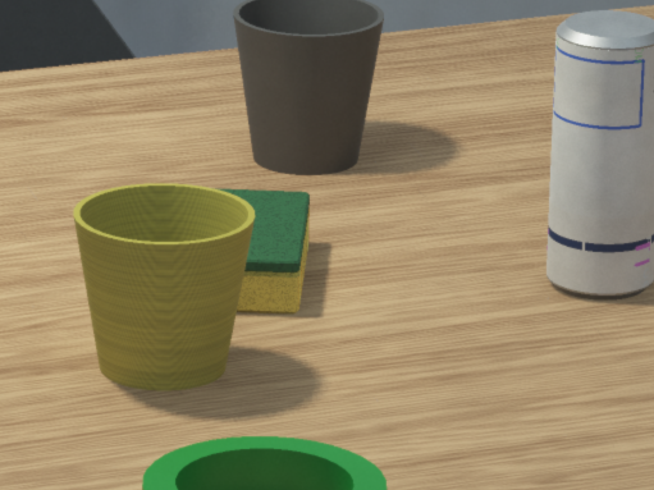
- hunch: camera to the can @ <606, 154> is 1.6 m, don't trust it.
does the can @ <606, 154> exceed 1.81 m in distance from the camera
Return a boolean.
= True
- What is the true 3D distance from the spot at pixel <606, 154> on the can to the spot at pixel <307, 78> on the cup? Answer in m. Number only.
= 0.23
